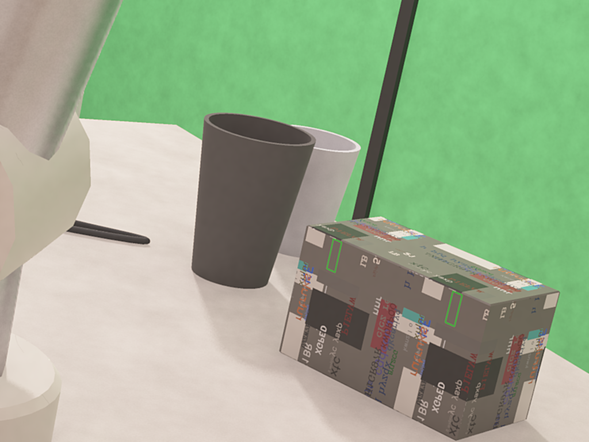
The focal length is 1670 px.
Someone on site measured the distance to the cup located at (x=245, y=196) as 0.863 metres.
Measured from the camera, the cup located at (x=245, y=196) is 0.863 metres away.
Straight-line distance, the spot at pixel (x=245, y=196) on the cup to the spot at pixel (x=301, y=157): 0.036 metres.
